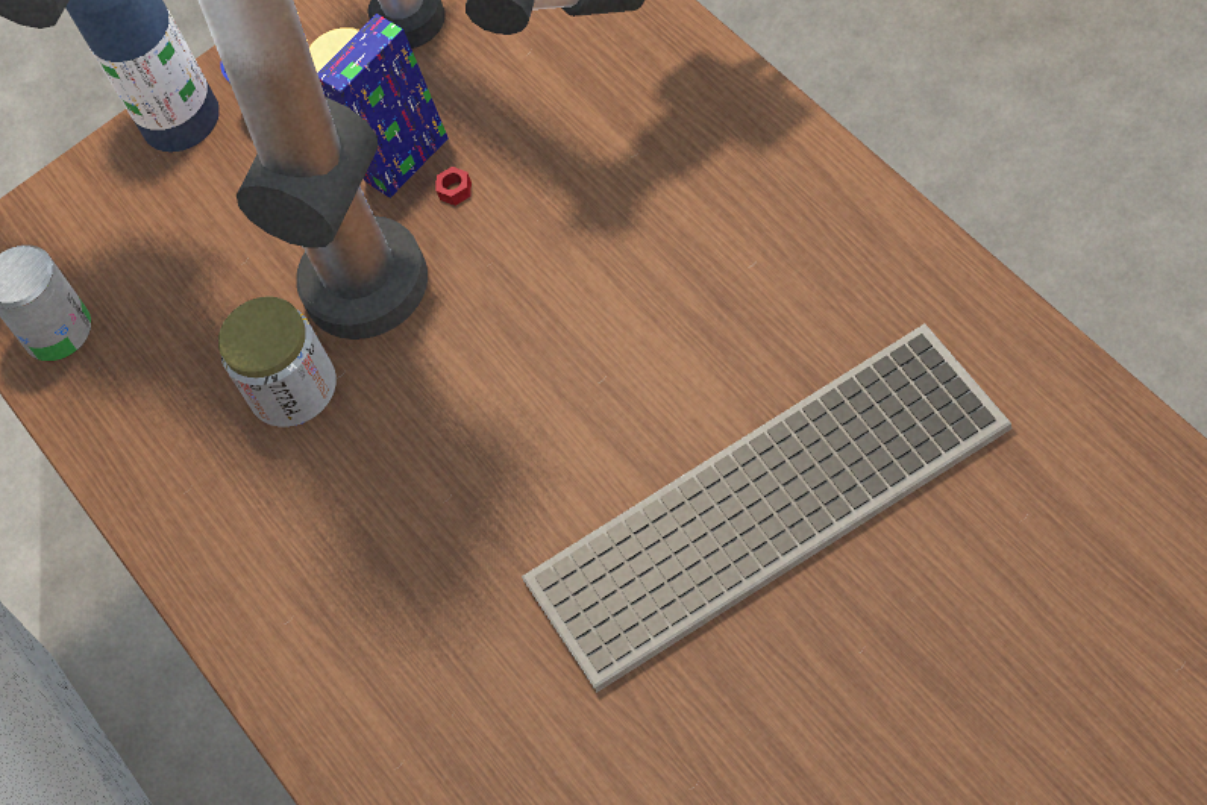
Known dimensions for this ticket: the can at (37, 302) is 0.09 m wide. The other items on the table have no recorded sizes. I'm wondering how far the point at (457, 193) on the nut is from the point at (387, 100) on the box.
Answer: I get 0.15 m.
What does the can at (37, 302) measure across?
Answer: 0.09 m
